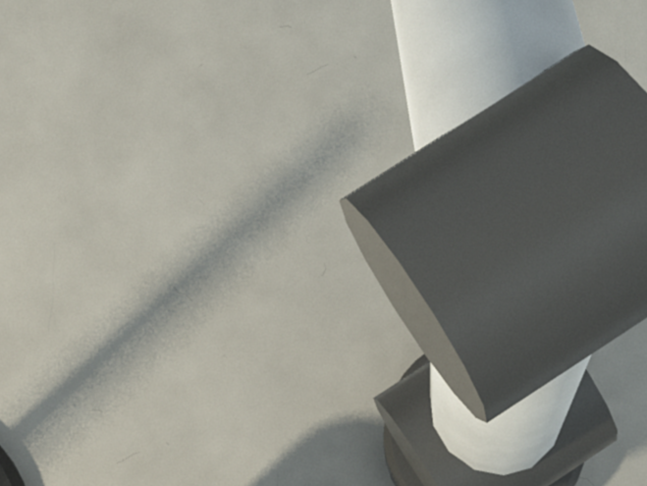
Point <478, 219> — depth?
54 cm

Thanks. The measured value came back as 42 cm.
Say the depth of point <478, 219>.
42 cm

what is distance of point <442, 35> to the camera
47.6 cm

